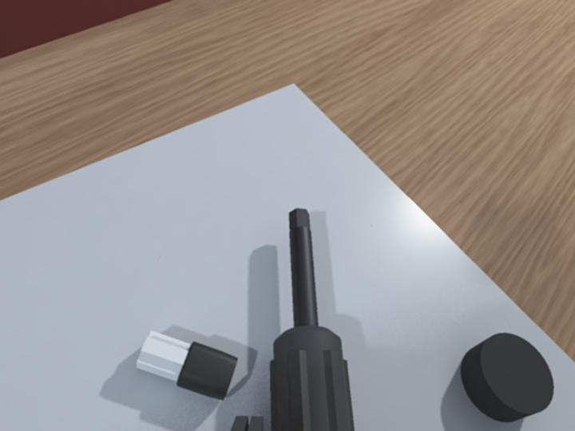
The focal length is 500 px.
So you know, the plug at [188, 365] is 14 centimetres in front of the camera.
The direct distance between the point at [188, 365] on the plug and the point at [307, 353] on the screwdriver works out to 3.4 centimetres.
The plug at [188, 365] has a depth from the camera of 14 centimetres.
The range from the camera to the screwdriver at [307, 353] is 14 centimetres.
